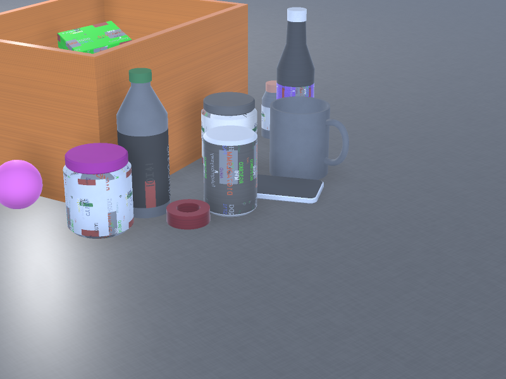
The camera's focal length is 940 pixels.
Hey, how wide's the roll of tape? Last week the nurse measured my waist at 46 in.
Around 2.3 in
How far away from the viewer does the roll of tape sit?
Around 48.9 in
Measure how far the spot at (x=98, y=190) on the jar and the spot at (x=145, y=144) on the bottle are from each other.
Around 3.8 in
